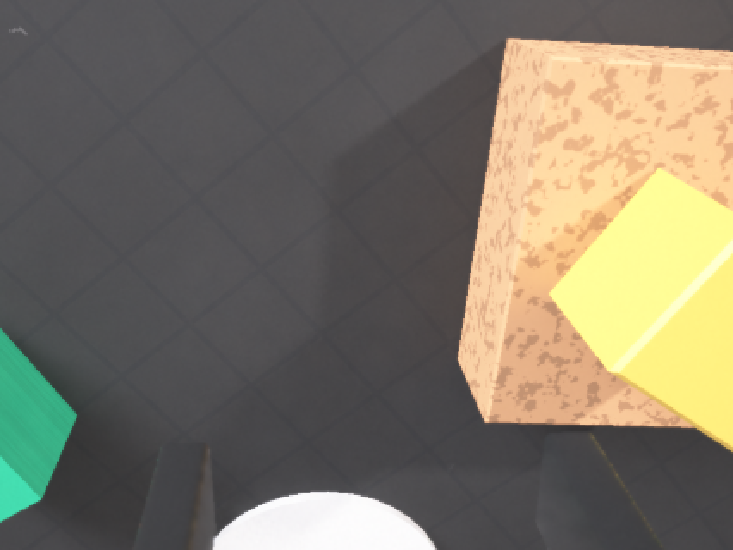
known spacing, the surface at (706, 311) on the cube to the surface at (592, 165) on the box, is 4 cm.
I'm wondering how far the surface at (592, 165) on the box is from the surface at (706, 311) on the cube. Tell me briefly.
Based on your figure, 4 cm.
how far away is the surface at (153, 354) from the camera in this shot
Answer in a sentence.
The depth is 20.4 cm.
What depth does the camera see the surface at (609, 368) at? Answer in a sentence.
It's 14.2 cm away.
